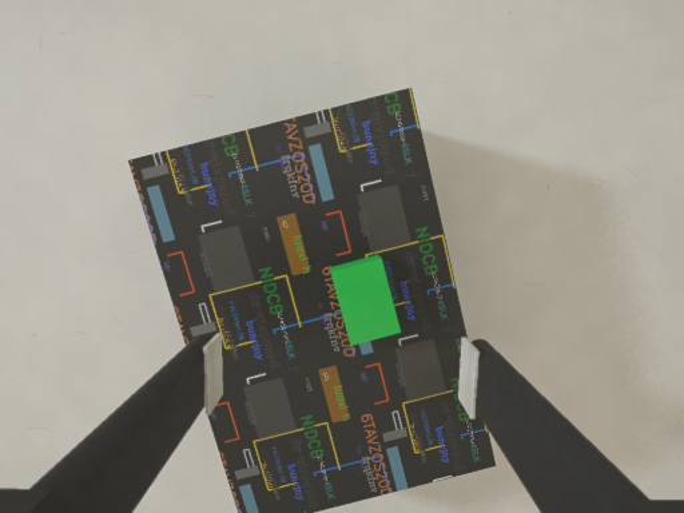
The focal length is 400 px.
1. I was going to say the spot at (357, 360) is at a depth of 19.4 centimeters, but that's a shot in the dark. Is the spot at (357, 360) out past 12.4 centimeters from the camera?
yes
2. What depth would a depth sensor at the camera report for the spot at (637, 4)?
Approximately 22.6 centimeters.
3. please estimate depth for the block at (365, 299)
I'd say 16.2 centimeters.
